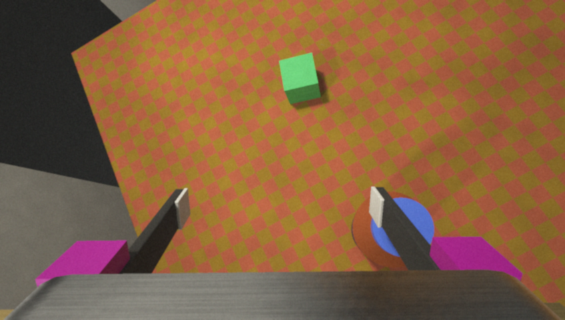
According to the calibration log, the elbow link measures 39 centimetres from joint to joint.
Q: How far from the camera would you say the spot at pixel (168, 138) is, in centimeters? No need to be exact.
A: 38 centimetres.
